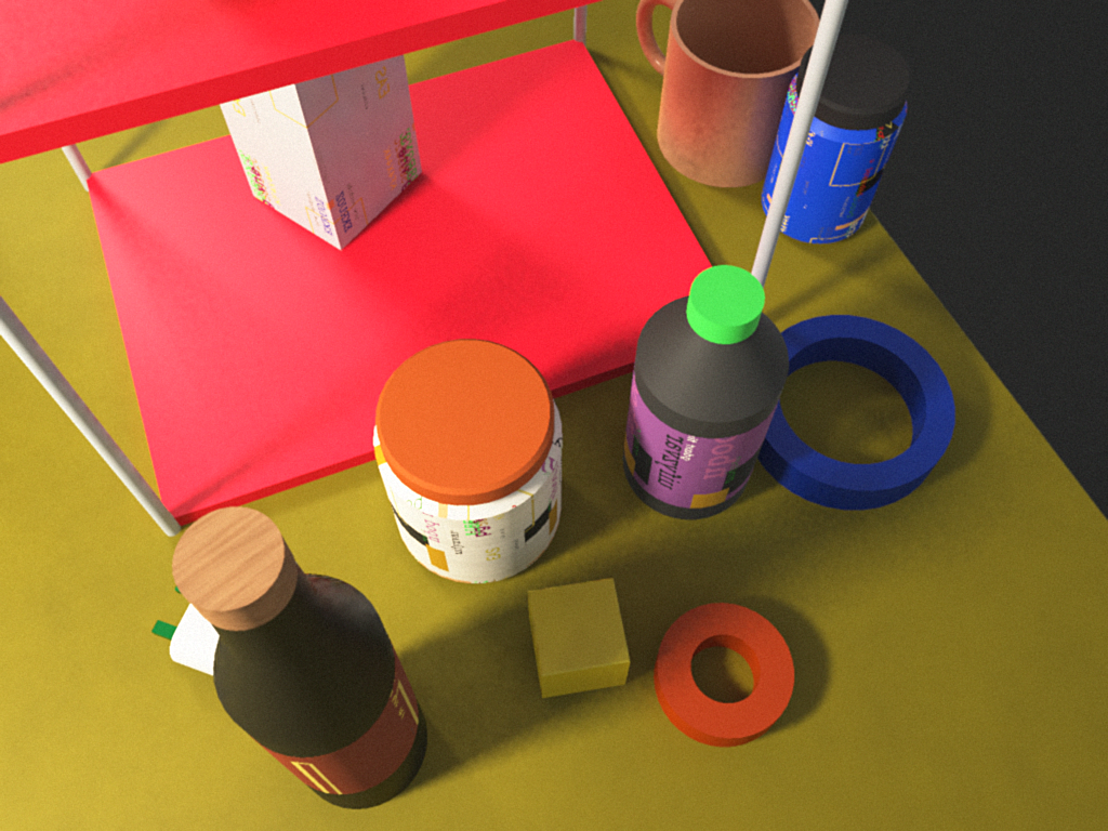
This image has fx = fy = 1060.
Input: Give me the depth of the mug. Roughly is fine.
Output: approximately 59 centimetres
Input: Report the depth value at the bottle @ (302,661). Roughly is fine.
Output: approximately 33 centimetres
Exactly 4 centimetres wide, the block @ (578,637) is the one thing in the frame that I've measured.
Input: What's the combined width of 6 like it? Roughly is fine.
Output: 24 centimetres
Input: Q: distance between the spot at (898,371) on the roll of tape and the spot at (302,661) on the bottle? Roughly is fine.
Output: approximately 37 centimetres
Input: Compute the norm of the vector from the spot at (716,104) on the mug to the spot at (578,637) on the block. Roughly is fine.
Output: approximately 31 centimetres
